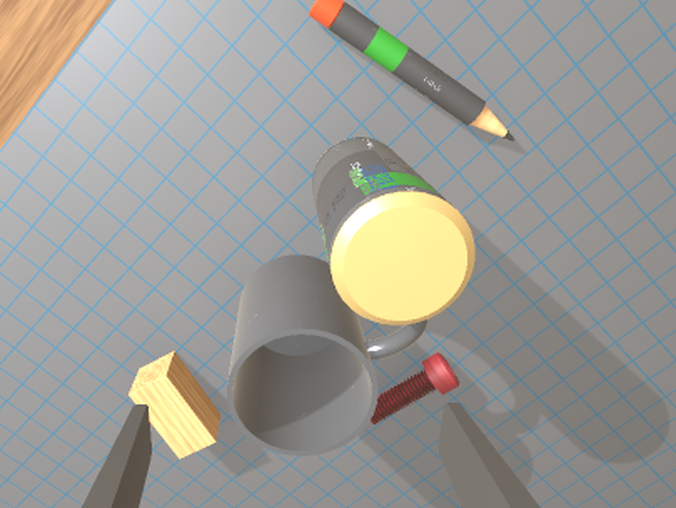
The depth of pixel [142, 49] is 11.4 in.
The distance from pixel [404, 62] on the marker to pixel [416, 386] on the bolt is 7.8 in.
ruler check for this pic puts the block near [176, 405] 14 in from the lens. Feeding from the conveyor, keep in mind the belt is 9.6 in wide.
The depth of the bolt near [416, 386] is 15.1 in.
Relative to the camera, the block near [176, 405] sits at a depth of 14 in.
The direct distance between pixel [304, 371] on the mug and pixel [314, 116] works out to 6.5 in.
